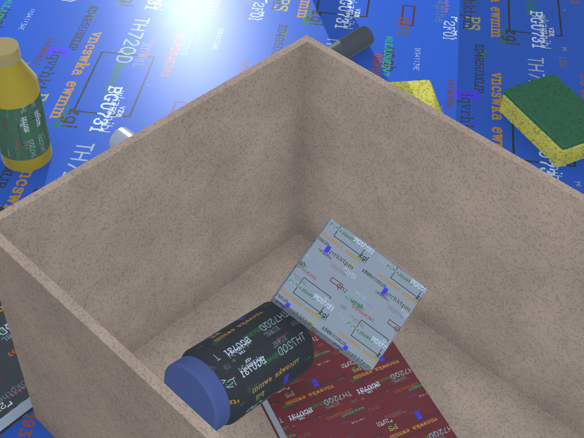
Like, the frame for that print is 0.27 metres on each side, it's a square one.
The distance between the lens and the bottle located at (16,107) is 0.892 metres.
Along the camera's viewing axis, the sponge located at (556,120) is 0.98 metres out.
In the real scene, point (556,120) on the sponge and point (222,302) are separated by 0.405 metres, point to point.
